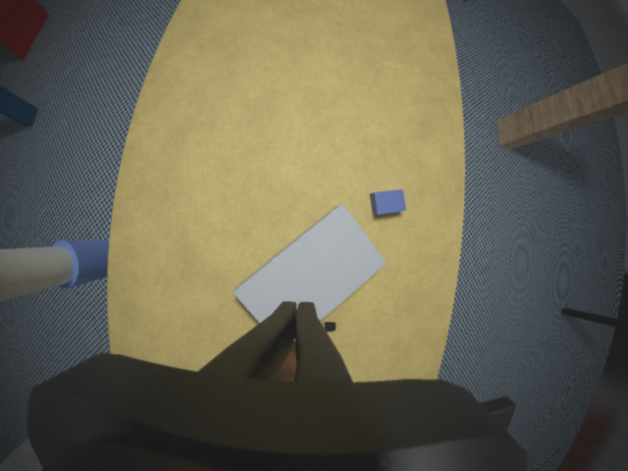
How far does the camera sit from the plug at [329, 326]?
449mm

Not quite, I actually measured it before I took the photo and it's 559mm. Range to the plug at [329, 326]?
559mm

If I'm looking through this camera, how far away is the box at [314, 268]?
501mm

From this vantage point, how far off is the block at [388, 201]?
565mm

